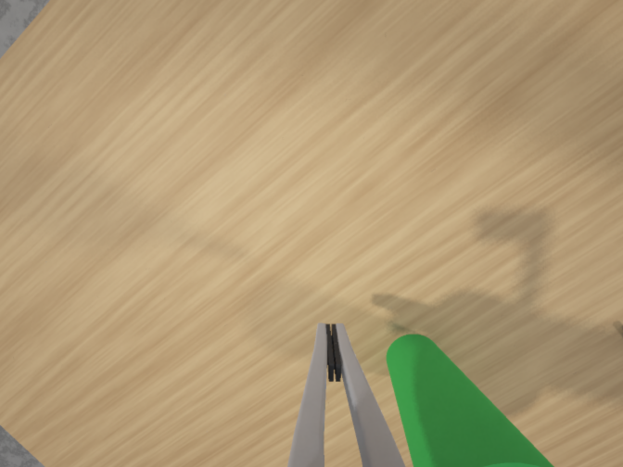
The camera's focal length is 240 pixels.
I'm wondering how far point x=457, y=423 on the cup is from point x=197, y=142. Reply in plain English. Between point x=457, y=423 on the cup and point x=197, y=142, the distance is 25.3 centimeters.
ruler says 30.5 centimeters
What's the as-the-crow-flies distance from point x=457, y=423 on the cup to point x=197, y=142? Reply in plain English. Measured point to point, point x=457, y=423 on the cup and point x=197, y=142 are 30.5 centimeters apart.
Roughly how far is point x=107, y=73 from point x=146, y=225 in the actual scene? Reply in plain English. As the crow flies, point x=107, y=73 to point x=146, y=225 is 14.9 centimeters.
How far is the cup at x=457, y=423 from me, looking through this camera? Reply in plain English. Relative to the camera, the cup at x=457, y=423 sits at a depth of 15.4 centimeters.
